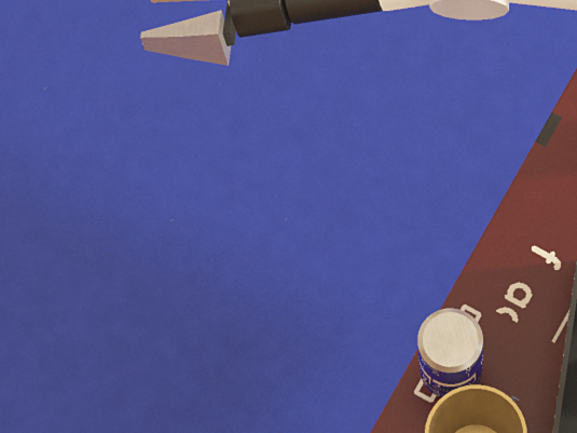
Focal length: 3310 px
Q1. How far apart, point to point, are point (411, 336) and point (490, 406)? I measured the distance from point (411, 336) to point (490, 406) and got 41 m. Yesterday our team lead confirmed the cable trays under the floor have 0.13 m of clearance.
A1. I think there's been a mix-up: it looks like 0.73 m, not 41 m.

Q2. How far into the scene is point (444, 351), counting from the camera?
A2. 2.66 m

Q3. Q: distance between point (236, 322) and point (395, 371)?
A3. 0.17 m

